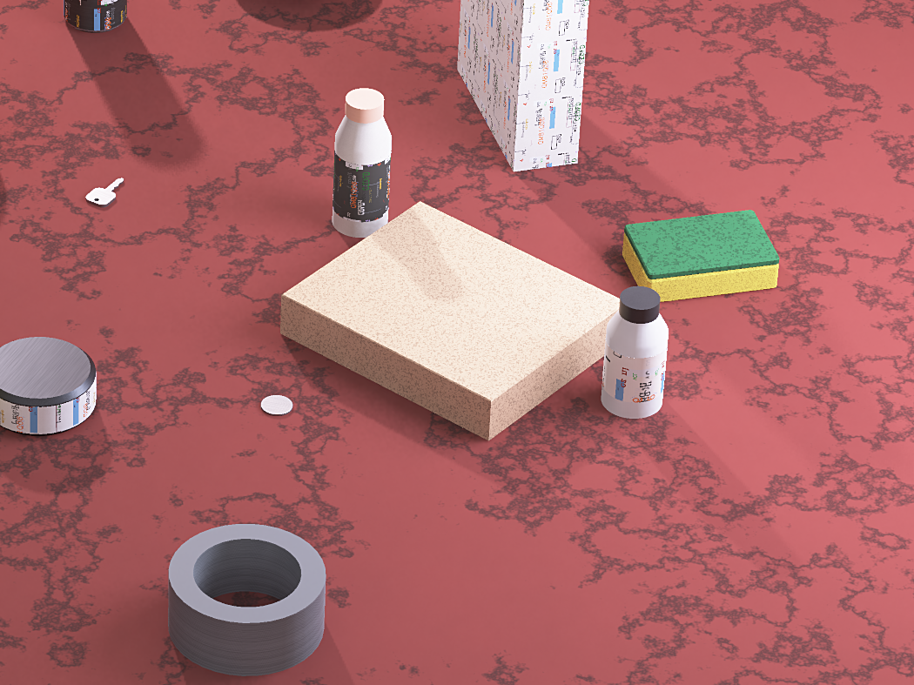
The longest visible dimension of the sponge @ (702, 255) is 11 cm.
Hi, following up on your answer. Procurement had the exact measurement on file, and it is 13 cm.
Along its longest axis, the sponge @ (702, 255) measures 13 cm.
